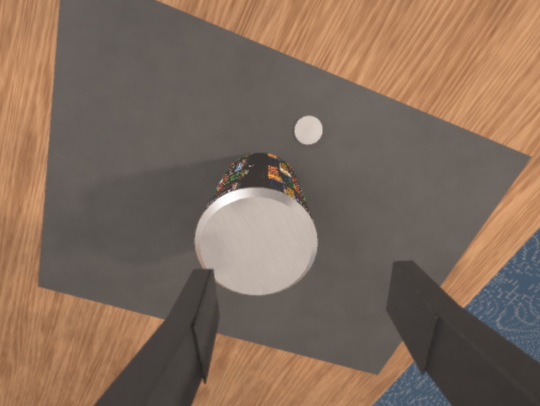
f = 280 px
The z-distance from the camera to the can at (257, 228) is 6.2 in.
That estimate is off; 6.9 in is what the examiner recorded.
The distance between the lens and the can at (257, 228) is 6.9 in.
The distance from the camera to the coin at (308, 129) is 10.6 in.
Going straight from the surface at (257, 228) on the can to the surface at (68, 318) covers 13.2 in.
